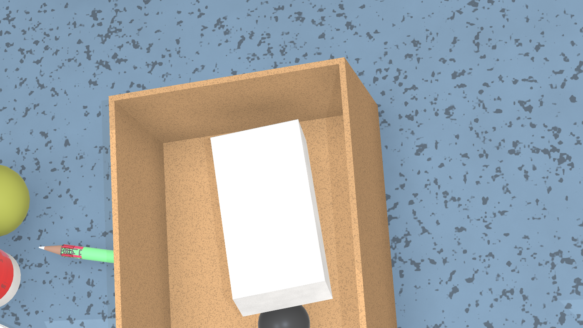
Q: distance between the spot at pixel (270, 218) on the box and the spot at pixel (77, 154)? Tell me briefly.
Just about 24 cm.

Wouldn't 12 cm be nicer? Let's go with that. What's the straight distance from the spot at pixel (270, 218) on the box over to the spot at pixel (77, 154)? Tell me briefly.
Around 24 cm, point to point.

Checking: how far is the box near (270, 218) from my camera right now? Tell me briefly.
129 cm, roughly.

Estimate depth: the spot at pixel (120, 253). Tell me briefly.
I'd estimate 128 cm.

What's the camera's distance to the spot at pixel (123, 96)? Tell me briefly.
132 cm or so.

